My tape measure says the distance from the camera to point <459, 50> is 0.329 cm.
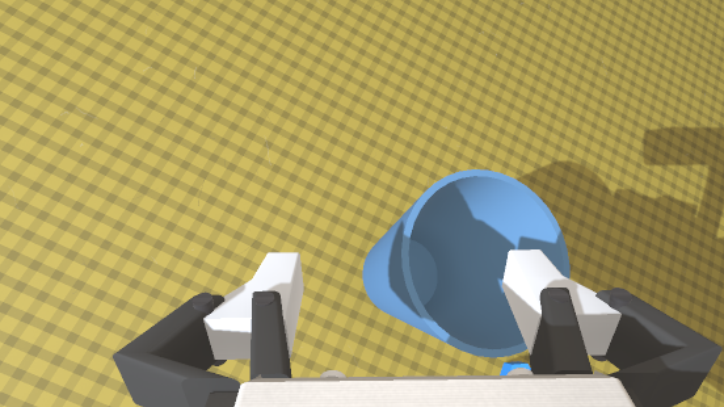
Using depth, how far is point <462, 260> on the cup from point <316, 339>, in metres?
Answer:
0.1 m
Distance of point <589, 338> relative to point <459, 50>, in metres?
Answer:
Roughly 0.274 m.
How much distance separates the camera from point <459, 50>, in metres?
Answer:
I think there's been a mix-up: it looks like 0.329 m, not 0.329 cm.
